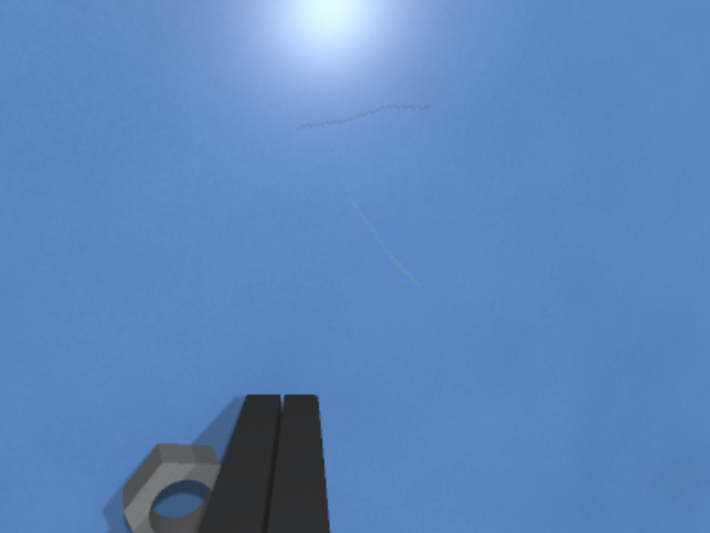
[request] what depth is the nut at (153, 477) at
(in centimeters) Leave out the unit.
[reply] 9
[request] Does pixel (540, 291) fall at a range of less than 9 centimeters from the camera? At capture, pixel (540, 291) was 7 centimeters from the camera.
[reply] Yep.
